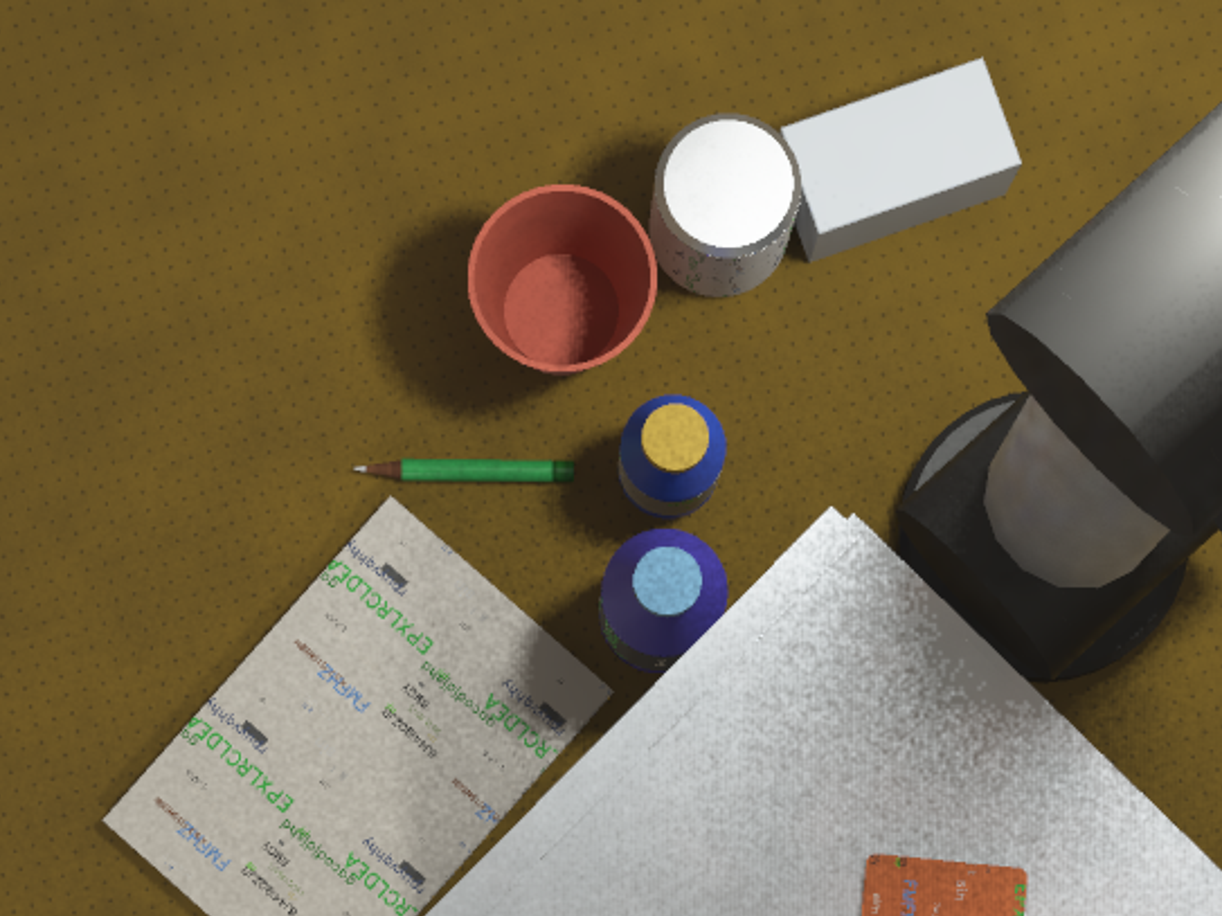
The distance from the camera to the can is 2.18 m.
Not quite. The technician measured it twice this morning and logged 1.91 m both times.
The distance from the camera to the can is 1.91 m.
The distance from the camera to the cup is 2.01 m.
